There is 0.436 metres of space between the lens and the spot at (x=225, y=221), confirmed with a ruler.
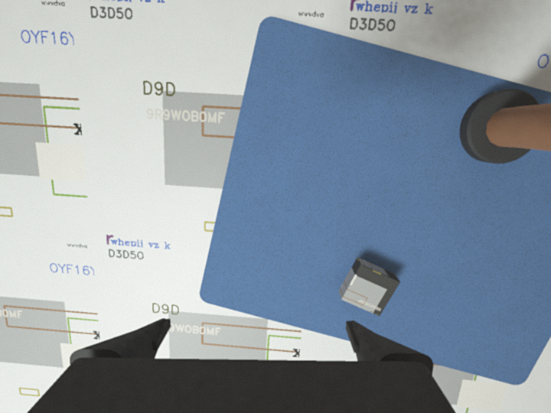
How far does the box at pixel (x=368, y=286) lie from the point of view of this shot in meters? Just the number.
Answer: 0.417
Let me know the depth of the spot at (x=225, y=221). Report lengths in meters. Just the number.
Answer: 0.436
